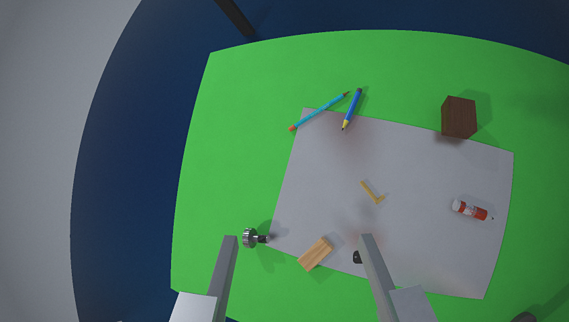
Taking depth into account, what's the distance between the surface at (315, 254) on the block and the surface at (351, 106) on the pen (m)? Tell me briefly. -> Close to 0.263 m.
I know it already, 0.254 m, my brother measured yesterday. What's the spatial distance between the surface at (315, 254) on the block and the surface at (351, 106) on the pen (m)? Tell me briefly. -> Straight line: 0.254 m.
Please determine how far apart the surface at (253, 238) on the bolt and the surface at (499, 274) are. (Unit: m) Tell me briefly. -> Straight line: 0.453 m.
